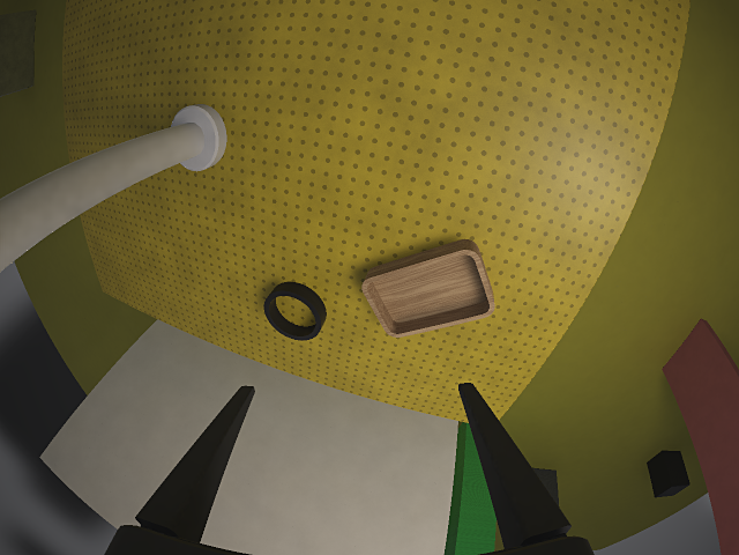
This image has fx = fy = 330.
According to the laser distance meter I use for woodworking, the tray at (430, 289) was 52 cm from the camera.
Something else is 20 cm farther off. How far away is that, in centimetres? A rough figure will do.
72 cm
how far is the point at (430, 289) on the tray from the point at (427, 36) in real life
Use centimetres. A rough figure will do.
around 38 cm
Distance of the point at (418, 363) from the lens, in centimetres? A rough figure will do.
around 62 cm
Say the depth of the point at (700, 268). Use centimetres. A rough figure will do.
around 103 cm
